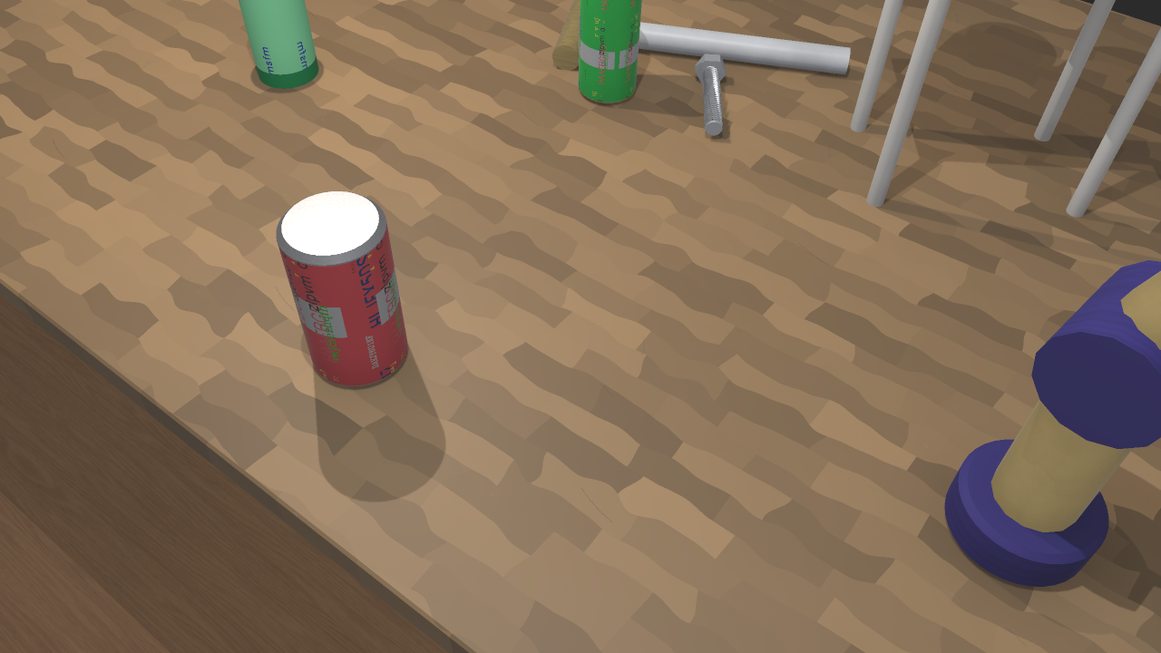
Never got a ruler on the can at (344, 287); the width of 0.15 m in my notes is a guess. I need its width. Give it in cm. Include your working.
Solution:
Depth ≈ 59.5 cm
Endpoints: (295, 303), (395, 274)
Size in the image = √((395 - 295)² + (303 - 274)²) = 104 px
Focal length ≈ 960 px
Real size = depth · size in the image / focal length = 59.5 · 104 / 960 = 6.4 cm
